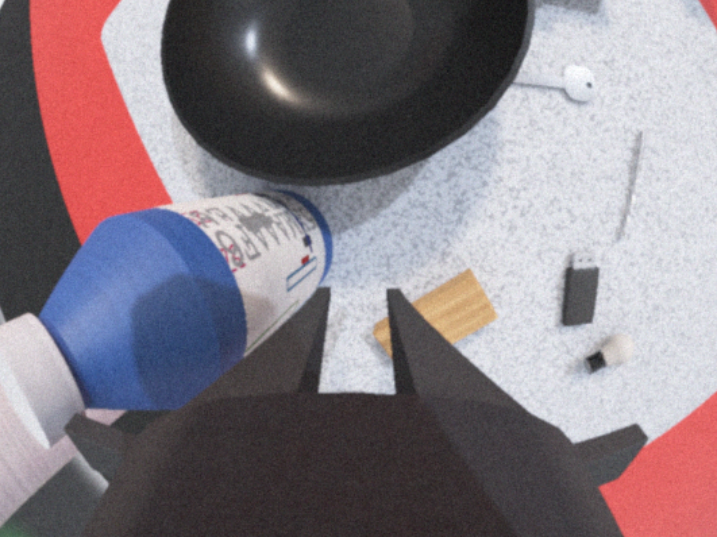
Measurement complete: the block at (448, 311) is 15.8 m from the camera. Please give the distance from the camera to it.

I think there's been a mix-up: it looks like 15.8 cm, not 15.8 m.

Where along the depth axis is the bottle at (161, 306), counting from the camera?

Somewhere near 6.7 cm.

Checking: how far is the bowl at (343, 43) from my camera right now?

About 14.2 cm from the camera.

